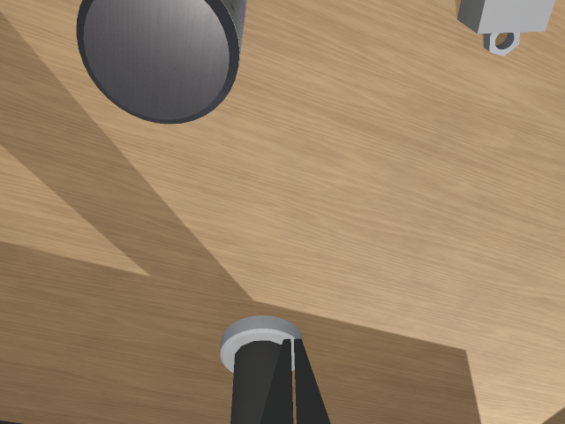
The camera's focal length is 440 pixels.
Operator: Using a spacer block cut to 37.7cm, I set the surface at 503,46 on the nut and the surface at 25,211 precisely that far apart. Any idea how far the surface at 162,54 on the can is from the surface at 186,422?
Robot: 51.7cm.
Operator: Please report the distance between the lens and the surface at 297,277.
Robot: 41.5cm.
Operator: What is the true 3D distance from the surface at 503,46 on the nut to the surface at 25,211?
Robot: 37.7cm.
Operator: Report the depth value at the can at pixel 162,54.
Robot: 17.3cm.
